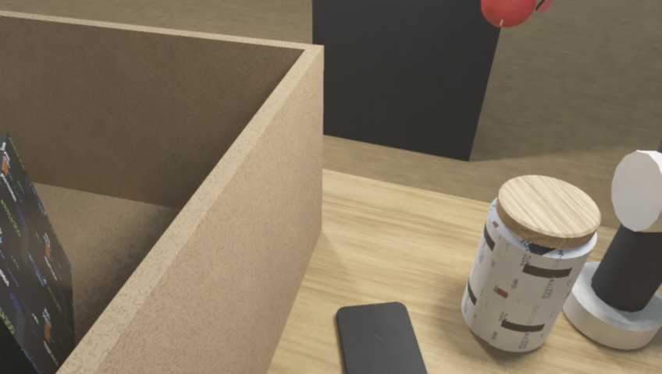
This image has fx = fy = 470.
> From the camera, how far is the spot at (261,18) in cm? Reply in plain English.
Seen from the camera, the spot at (261,18) lies at a depth of 326.7 centimetres.
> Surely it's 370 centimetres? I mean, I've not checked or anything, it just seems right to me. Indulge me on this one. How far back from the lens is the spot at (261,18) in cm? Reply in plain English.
In camera coordinates, the spot at (261,18) has a depth of 326.7 centimetres.
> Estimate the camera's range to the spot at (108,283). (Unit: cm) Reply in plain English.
Seen from the camera, the spot at (108,283) lies at a depth of 47 centimetres.
